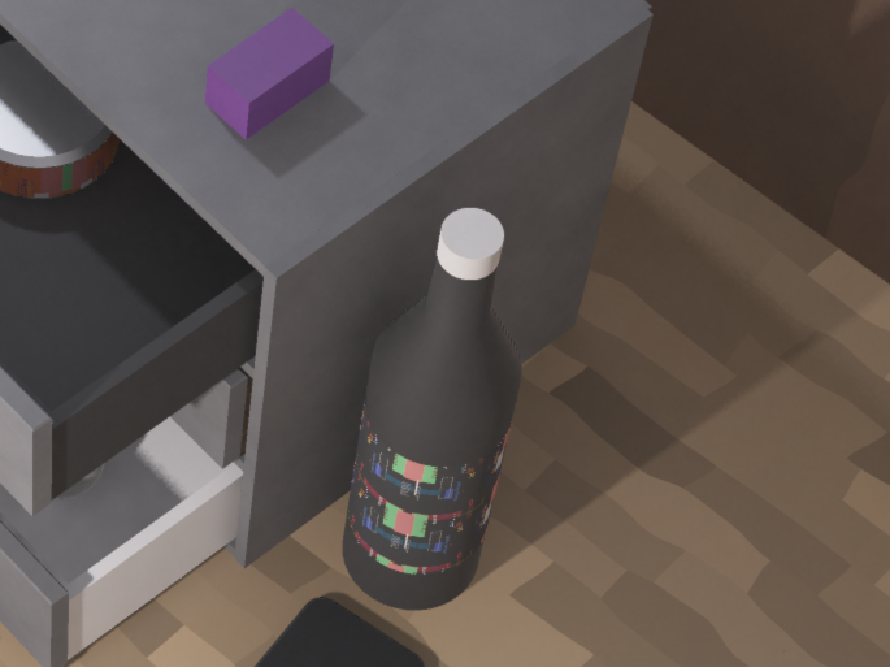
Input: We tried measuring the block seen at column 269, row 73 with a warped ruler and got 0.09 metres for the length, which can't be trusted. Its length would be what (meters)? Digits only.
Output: 0.06
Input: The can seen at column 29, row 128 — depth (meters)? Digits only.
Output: 1.7
